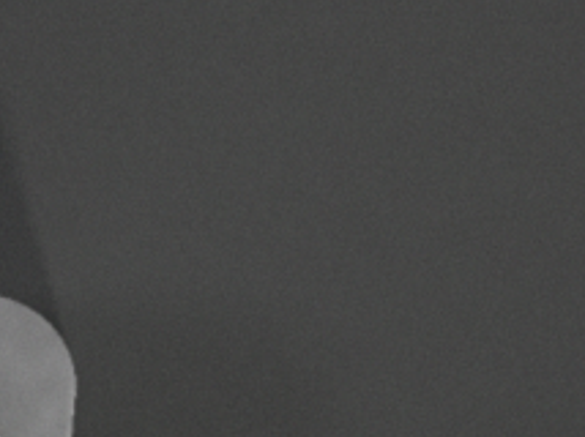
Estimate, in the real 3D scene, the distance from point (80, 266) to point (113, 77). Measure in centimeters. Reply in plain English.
About 4.8 centimeters, straight-line.
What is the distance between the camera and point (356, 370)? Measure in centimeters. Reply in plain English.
26 centimeters.
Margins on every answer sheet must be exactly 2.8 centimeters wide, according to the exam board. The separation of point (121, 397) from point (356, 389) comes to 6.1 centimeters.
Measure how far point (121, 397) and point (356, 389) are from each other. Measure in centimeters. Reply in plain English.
It's 6.1 centimeters, as stated.
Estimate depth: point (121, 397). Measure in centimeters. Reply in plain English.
That's 25.9 centimeters.
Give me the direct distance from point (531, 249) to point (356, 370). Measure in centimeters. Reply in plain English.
Straight line: 5.3 centimeters.
